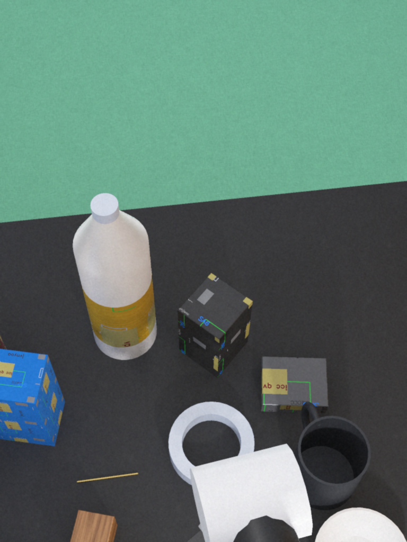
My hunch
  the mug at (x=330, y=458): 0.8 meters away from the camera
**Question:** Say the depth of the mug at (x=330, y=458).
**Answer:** 1.078 meters

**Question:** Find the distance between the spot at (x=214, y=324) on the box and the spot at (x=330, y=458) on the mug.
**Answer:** 0.234 meters

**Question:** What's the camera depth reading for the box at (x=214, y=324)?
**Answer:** 1.042 meters

